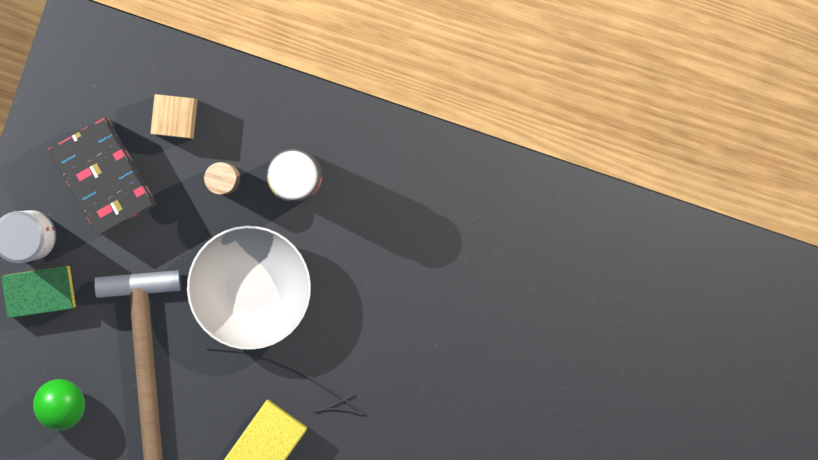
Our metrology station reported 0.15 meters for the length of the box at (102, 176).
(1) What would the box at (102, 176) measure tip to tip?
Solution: 0.15 meters
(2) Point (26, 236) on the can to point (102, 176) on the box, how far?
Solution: 0.15 meters
